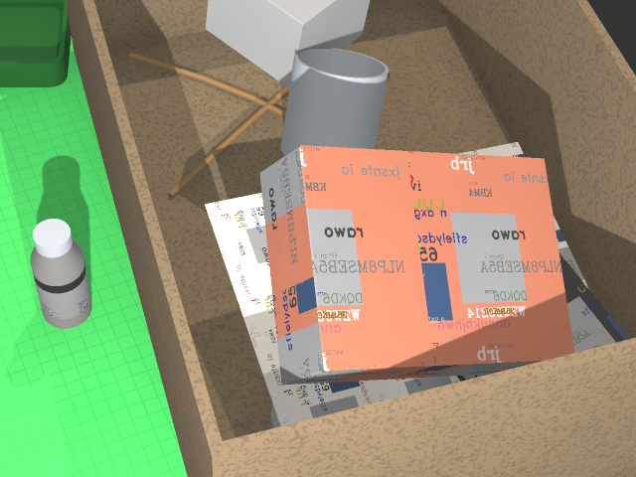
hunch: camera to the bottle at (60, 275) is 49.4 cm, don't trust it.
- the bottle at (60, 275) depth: 99.3 cm
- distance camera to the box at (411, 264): 85.3 cm
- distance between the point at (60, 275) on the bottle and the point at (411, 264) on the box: 30.9 cm
